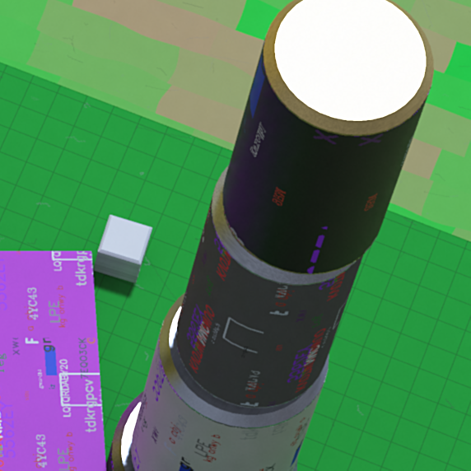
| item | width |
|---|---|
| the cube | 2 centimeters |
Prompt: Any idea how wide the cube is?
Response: 2 centimeters.

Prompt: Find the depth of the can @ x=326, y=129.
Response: 153 centimeters.

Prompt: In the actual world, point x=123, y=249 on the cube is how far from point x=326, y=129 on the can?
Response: 36 centimeters.

